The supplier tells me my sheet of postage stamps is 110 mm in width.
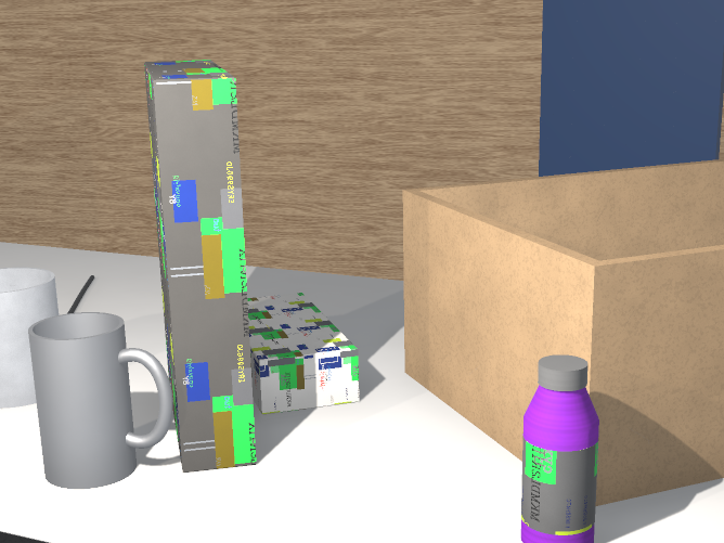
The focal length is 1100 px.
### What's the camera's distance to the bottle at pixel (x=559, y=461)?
Approximately 663 mm.

